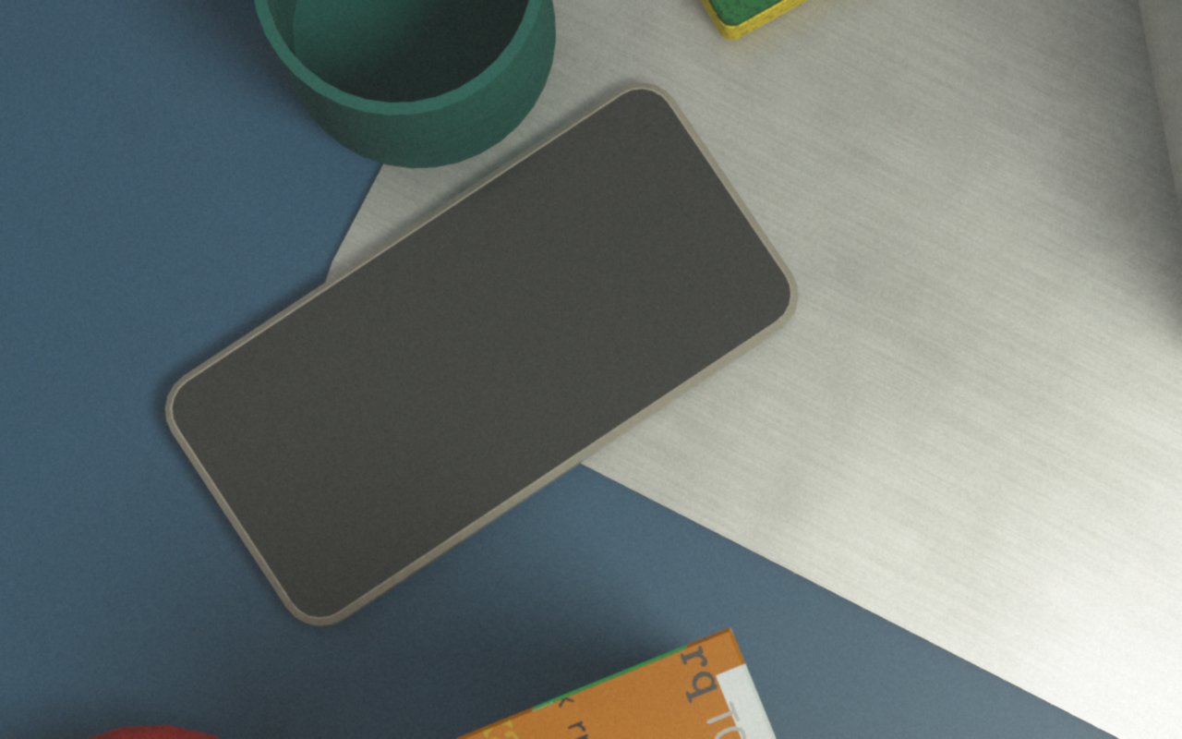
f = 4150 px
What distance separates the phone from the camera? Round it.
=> 105 centimeters
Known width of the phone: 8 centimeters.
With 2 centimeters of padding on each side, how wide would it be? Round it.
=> 12 centimeters
